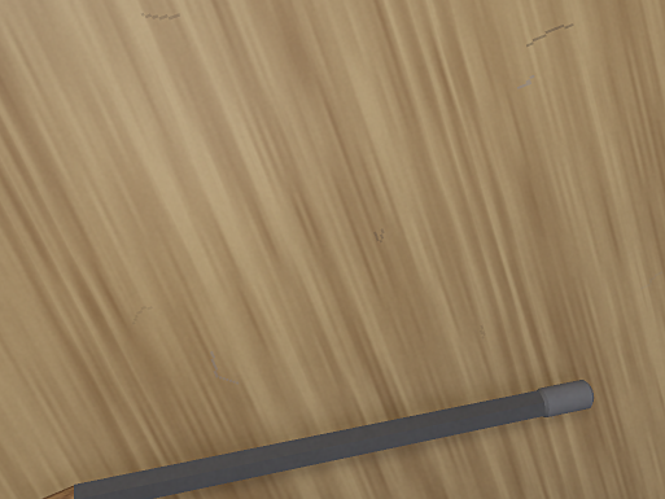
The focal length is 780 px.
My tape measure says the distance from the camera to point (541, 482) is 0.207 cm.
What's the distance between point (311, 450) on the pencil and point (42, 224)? 0.078 meters
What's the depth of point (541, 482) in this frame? That 0.207 cm doesn't fit this picture. I'd estimate 0.207 meters.
